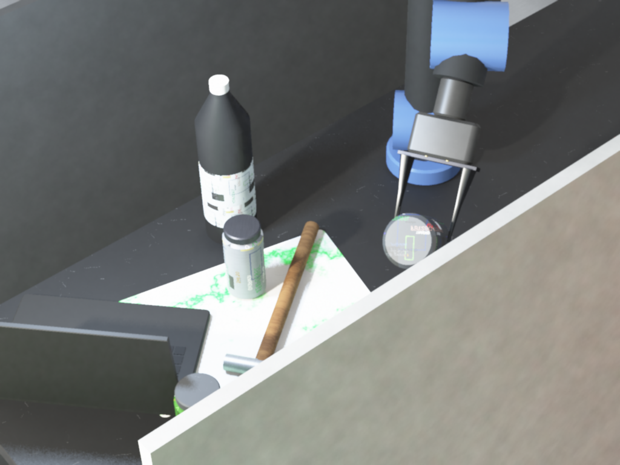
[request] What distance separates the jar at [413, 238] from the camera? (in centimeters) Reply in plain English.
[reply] The jar at [413, 238] is at a depth of 188 centimetres.
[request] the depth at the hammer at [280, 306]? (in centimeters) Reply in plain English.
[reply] The z-distance from the camera to the hammer at [280, 306] is 201 centimetres.
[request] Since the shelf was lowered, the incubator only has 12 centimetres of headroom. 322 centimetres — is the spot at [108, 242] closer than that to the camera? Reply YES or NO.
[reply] YES.
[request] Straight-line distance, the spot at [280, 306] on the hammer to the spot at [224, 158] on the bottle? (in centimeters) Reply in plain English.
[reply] A straight line from the spot at [280, 306] on the hammer to the spot at [224, 158] on the bottle would be 25 centimetres long.
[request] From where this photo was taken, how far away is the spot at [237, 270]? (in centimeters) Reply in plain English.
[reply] The range from the camera to the spot at [237, 270] is 201 centimetres.
